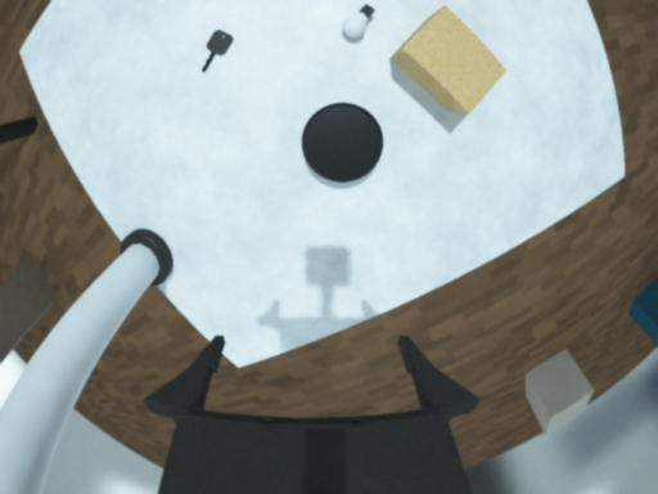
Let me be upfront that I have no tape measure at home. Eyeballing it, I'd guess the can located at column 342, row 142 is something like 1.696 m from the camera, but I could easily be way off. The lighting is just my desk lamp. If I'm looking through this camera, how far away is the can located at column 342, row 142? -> Its depth is about 0.274 m.
